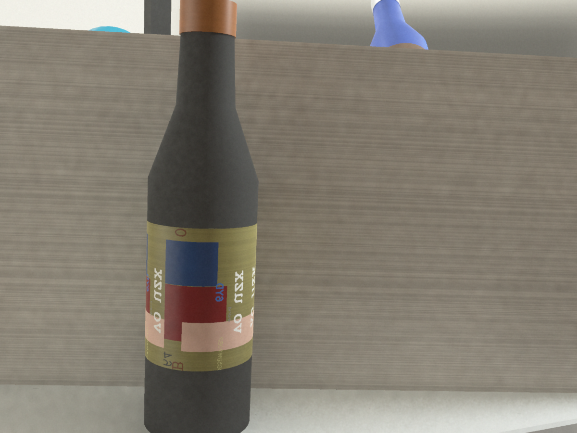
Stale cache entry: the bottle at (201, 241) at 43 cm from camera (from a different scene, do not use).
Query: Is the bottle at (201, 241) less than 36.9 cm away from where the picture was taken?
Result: Yes
